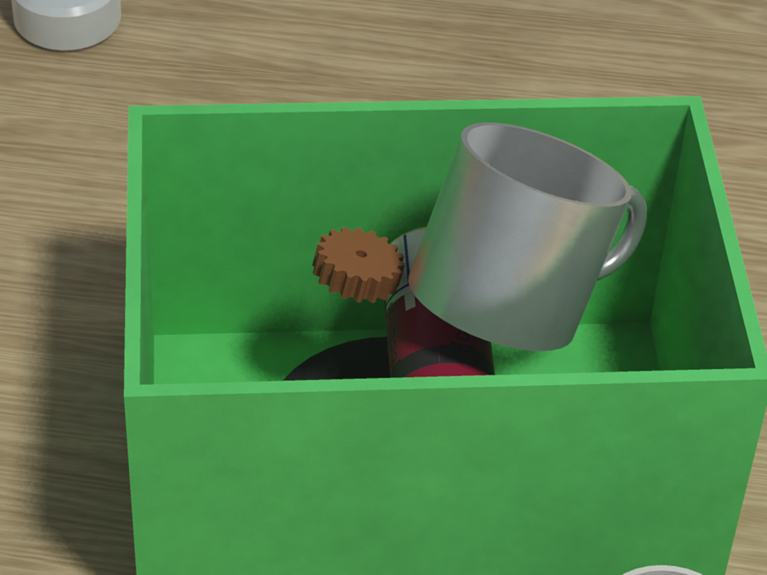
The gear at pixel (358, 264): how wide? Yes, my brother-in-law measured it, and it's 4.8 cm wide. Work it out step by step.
True size ~ 4.8 cm (from the question)
Answer: 4.8 cm
